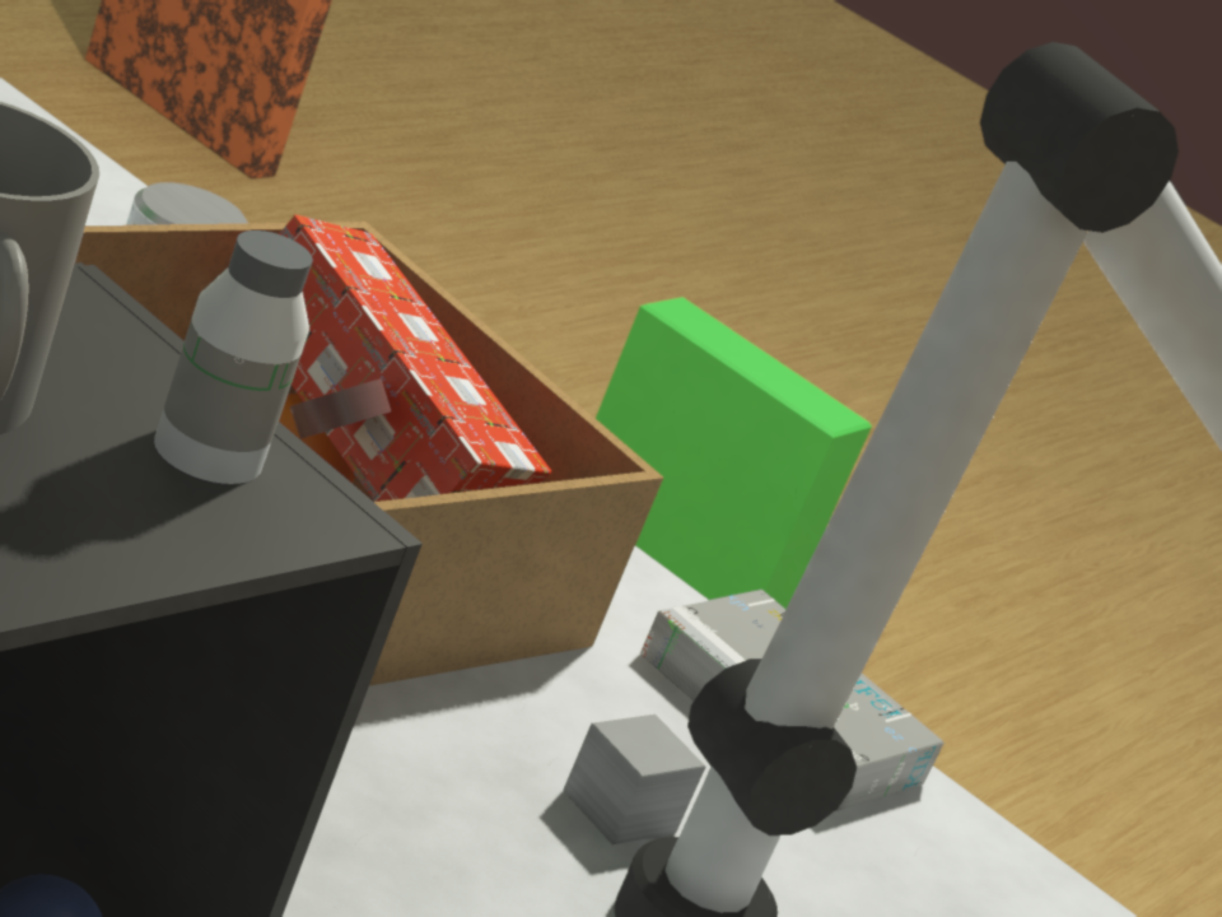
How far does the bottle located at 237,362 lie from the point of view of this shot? 100.4 cm
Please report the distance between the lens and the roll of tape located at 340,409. 142.7 cm
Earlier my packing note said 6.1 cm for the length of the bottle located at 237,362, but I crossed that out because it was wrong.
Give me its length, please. 10 cm
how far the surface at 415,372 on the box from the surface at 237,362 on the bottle 46.5 cm
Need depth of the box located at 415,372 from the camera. 146.8 cm
